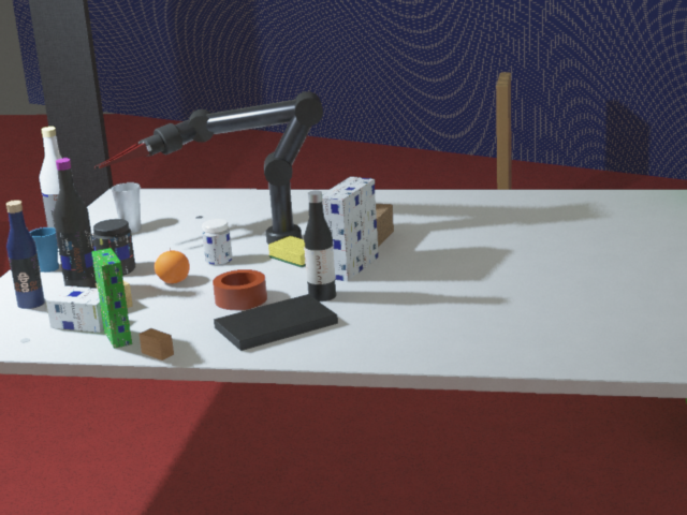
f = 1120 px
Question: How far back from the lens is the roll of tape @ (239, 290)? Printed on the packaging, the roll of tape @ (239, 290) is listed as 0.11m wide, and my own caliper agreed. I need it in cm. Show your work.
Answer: Physical size ≈ 11.0 cm (as stated)
Edge pixels: (214, 289), (266, 289)
Size in the image = 266 − 214 = 52 px
Distance from the camera = focal length × physical size ÷ size in the image = 1120 × 11.0 ÷ 52 = 236.9 cm
